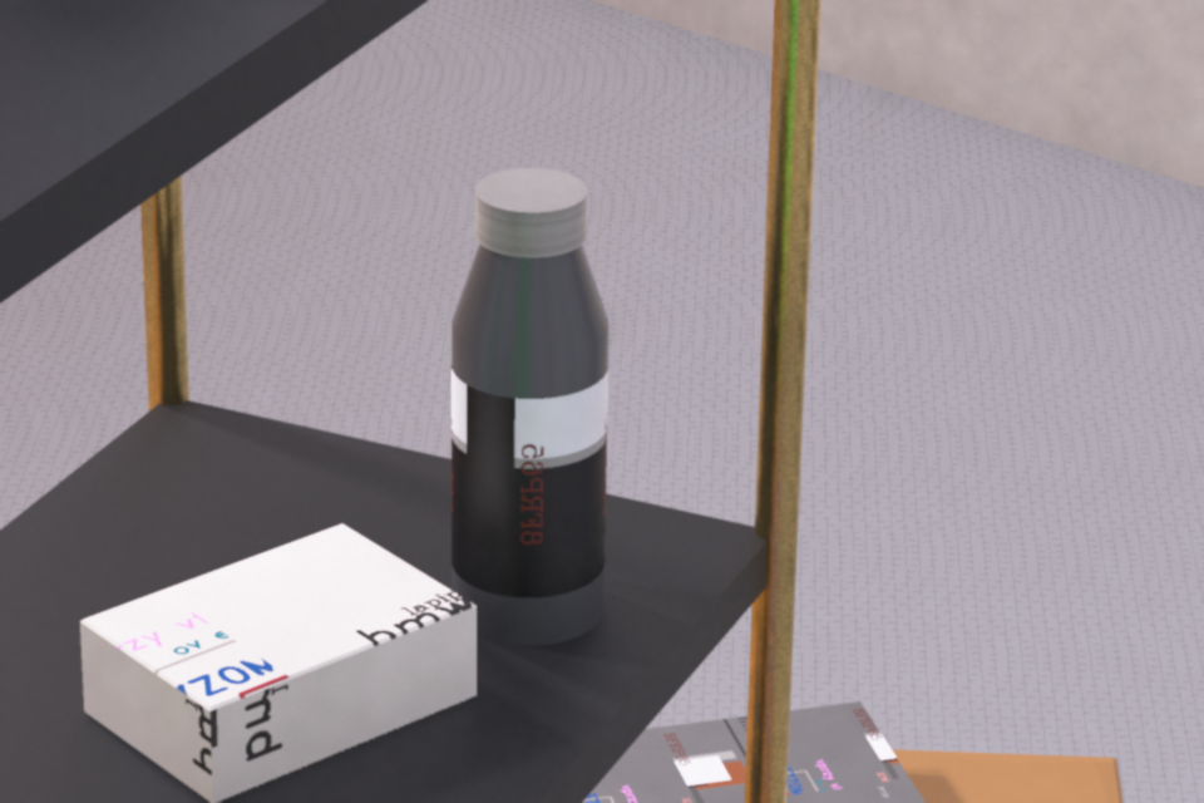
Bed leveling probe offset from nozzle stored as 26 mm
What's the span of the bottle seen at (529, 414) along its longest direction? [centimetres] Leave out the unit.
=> 13.2
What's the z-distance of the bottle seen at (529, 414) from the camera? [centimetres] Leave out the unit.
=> 105.1
